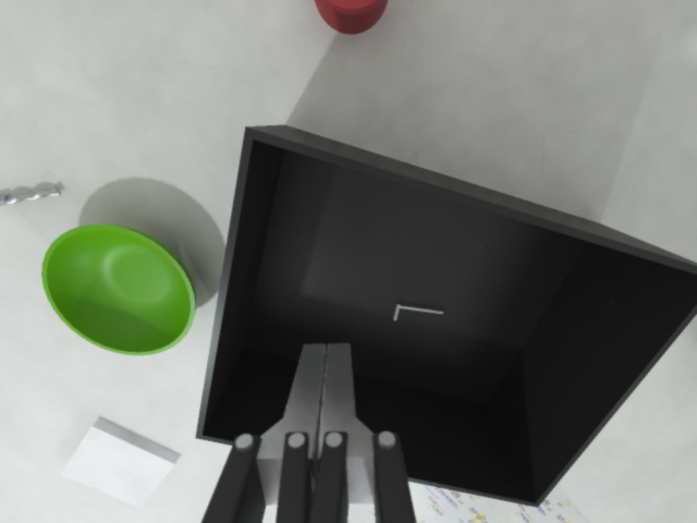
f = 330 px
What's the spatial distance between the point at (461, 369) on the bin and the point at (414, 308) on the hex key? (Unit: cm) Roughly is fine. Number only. 7
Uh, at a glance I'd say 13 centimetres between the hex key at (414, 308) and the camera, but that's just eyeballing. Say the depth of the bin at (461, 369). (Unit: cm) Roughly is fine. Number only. 27
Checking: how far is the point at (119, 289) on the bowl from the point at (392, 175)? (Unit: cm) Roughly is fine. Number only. 22
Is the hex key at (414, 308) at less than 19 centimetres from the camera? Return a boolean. False
